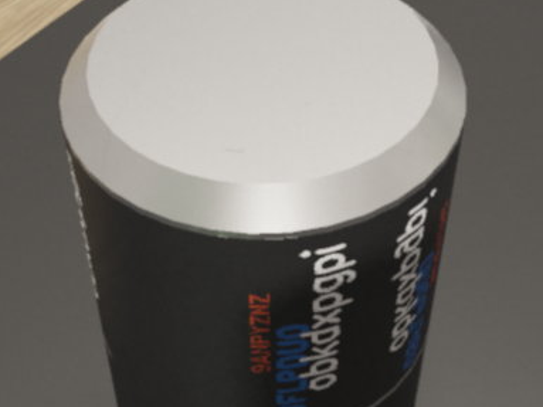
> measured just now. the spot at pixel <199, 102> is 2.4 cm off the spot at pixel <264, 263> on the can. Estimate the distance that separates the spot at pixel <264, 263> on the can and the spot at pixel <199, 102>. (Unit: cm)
2.4 cm
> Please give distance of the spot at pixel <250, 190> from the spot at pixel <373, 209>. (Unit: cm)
1.6 cm
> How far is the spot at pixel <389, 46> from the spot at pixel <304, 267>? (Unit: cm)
3.6 cm
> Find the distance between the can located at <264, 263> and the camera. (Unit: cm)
14.1 cm
